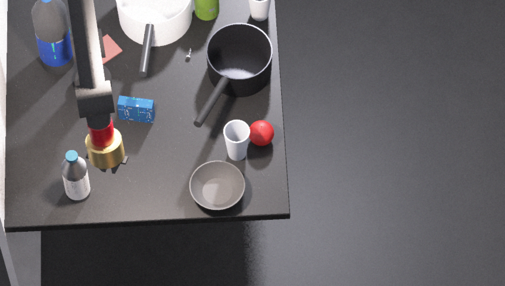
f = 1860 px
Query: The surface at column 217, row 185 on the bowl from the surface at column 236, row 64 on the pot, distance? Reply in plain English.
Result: About 0.36 m, straight-line.
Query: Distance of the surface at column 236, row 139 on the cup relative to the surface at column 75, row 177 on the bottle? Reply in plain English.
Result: ~0.43 m
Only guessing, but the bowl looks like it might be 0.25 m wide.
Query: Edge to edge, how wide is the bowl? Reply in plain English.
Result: Around 0.14 m, I'd say.
